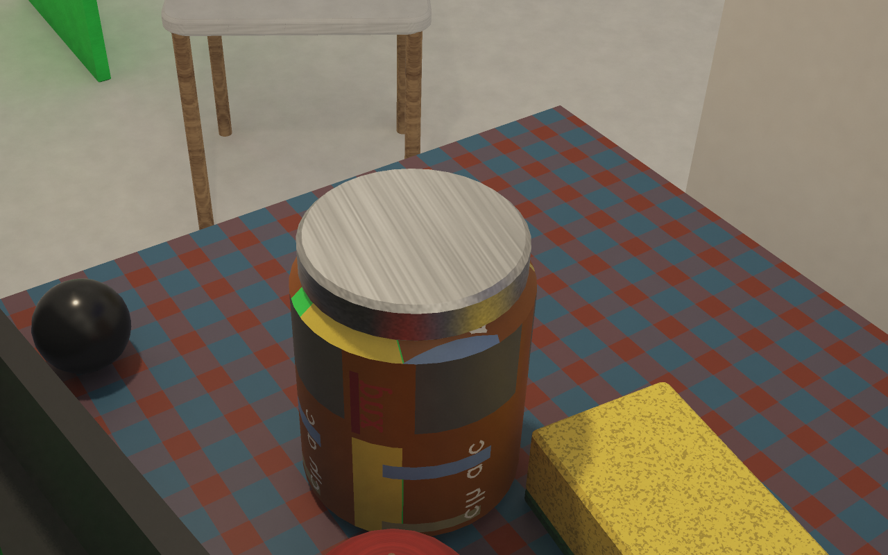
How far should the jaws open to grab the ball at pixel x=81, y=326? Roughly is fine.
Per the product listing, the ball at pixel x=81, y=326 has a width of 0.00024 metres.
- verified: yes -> That 0.00024 metres doesn't fit this picture. I'd estimate 0.04 metres.
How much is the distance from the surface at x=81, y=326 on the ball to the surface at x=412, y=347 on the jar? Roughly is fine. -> Around 0.17 metres.
